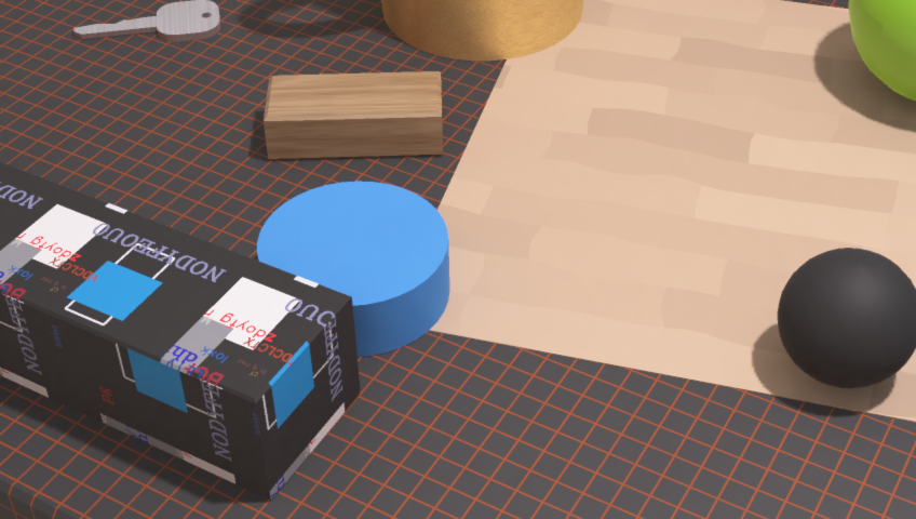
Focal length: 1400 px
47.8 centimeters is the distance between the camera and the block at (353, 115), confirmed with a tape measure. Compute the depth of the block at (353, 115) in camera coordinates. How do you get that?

Distance ~ 47.8 cm (as stated)
There's nothing to calculate: the depth is 47.8 cm.
